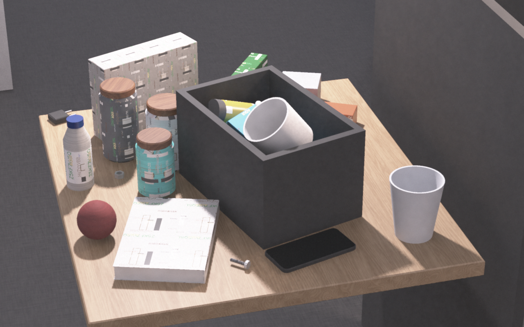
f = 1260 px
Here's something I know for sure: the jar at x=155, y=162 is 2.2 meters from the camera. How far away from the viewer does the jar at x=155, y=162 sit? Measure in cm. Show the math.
Distance from the camera ≈ 220.0 cm (as stated)
Answer: 220.0 cm
